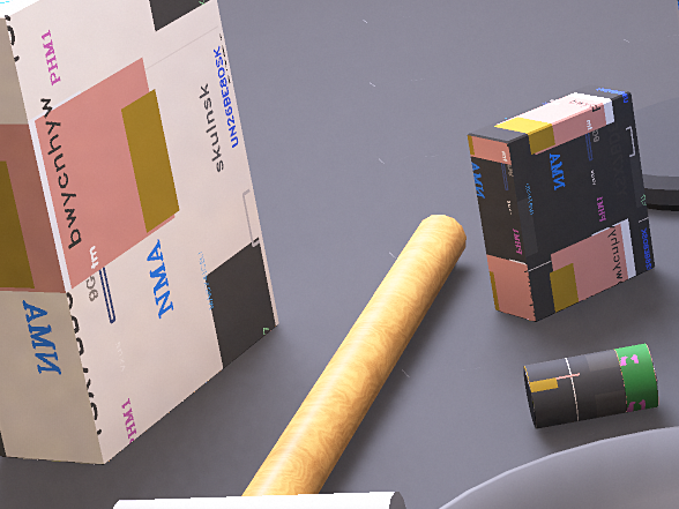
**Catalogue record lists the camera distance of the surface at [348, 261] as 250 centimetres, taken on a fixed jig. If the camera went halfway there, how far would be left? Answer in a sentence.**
It works out to 125 centimetres.

